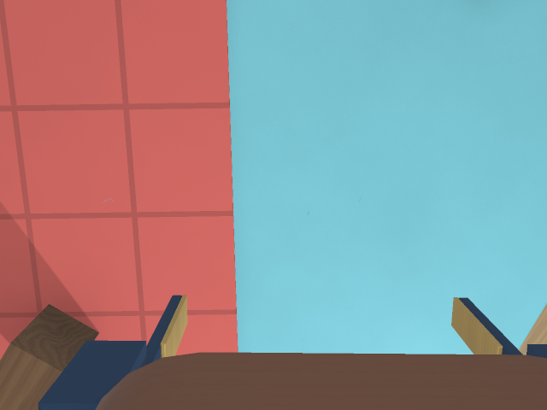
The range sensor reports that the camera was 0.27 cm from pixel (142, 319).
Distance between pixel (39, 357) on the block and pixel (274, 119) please 0.147 m
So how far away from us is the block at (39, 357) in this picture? 0.228 m
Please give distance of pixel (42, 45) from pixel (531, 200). 0.237 m
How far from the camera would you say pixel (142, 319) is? Roughly 0.267 m. The 0.27 cm figure must have the wrong number or unit.
